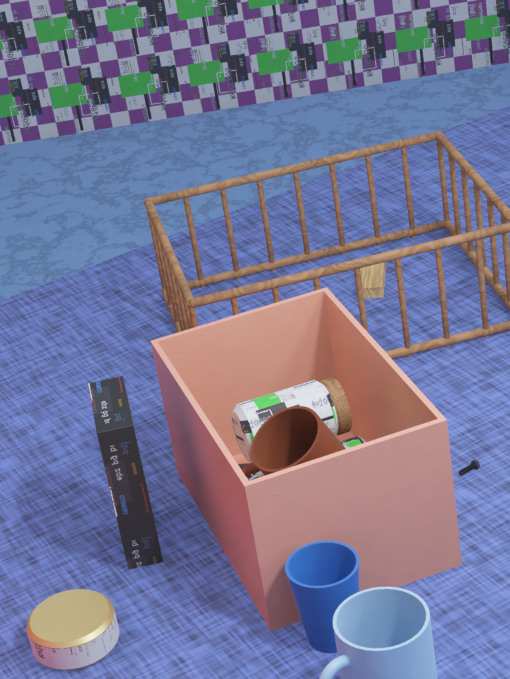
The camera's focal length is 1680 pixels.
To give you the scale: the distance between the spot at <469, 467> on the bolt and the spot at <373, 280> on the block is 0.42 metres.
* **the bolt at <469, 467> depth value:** 1.75 metres
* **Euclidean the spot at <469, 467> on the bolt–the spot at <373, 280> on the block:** 0.42 metres
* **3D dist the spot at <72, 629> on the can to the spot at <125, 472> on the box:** 0.16 metres
